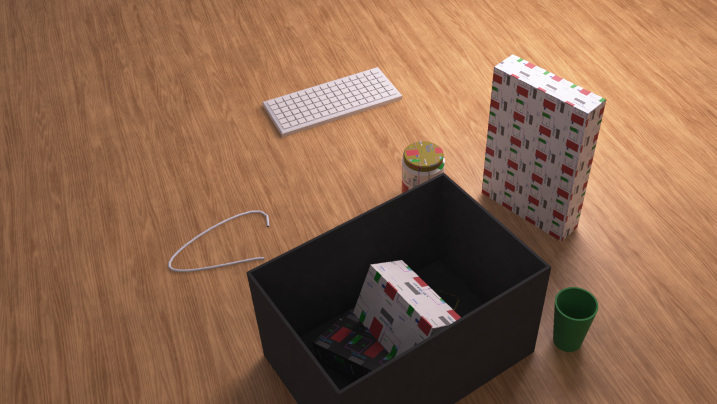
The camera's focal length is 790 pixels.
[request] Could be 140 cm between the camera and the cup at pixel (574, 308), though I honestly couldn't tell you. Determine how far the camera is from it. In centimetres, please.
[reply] 132.9
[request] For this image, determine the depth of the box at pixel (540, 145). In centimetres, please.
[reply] 141.5
